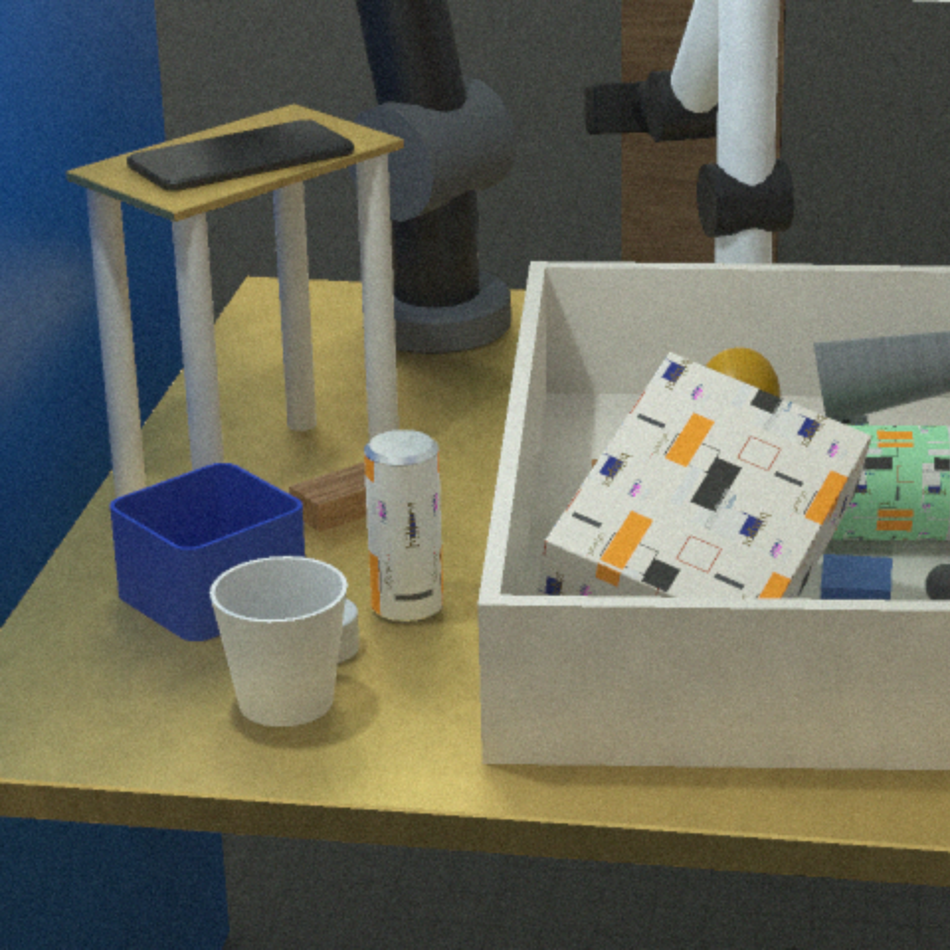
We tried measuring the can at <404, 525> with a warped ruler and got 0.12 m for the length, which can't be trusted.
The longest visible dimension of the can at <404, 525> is 0.14 m.
